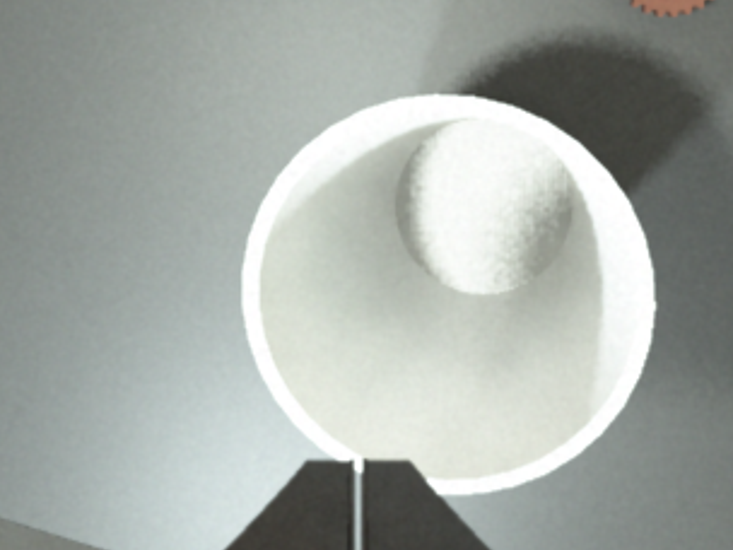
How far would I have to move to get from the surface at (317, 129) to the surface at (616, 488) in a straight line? 14.8 centimeters.
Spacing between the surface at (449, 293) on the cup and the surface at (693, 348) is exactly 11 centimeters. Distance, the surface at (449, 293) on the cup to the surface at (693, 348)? 11 centimeters.
